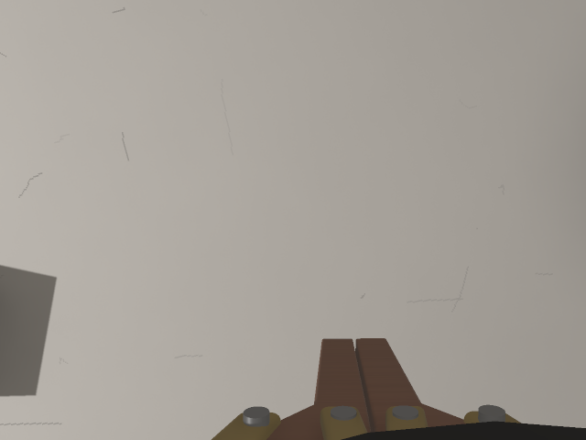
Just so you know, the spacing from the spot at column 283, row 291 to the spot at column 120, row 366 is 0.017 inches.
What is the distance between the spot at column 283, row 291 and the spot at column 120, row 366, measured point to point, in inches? About 3.2 inches, going by the photo. Is 0.017 inches a typo?
